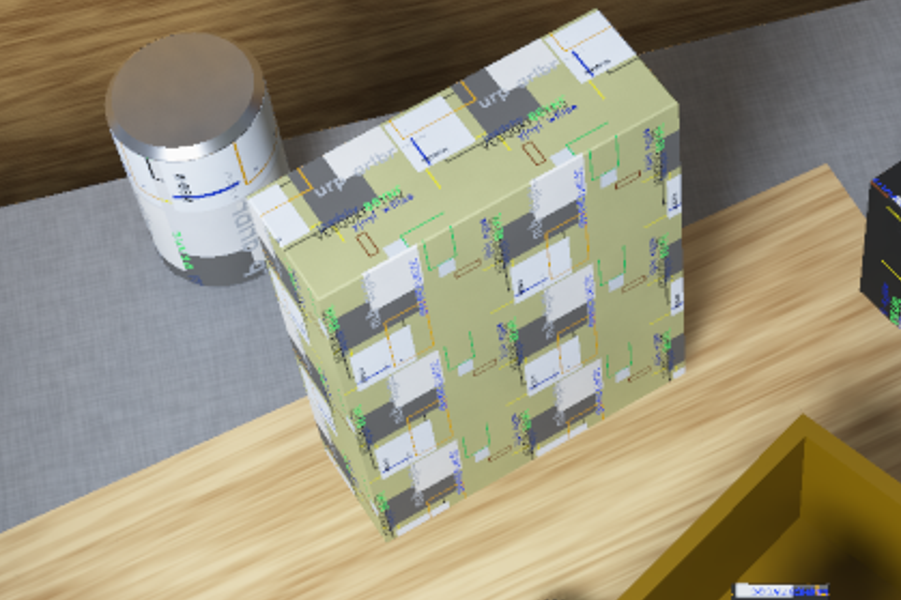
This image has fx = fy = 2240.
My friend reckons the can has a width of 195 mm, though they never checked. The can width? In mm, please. About 70 mm.
